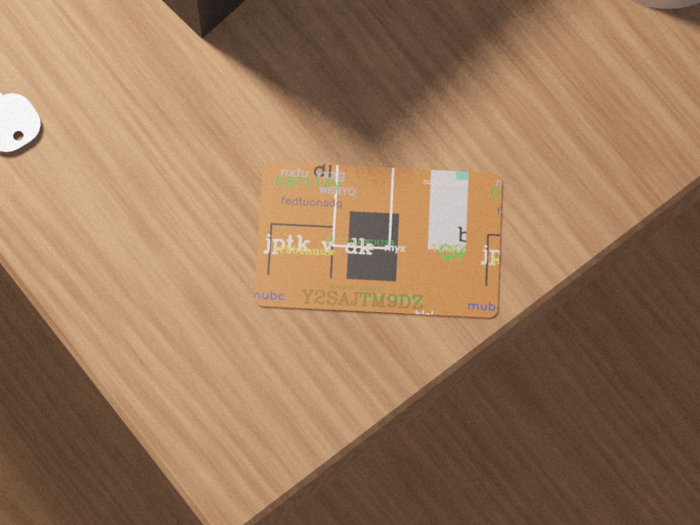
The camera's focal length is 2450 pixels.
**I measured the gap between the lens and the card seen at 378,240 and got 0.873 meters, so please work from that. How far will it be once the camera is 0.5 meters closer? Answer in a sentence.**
That comes to 0.373 meters.

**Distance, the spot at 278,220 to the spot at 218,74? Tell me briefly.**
Straight line: 0.06 meters.

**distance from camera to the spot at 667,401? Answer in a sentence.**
That's 1.601 meters.

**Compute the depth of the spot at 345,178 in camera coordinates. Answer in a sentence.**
That's 0.88 meters.

